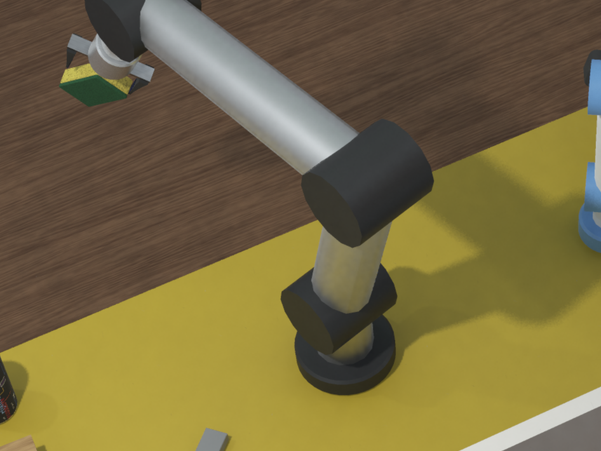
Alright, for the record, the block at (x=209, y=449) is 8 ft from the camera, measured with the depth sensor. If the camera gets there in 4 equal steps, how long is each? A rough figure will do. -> 2 ft
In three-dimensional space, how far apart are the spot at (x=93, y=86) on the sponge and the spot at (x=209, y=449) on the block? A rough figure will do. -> about 2 ft
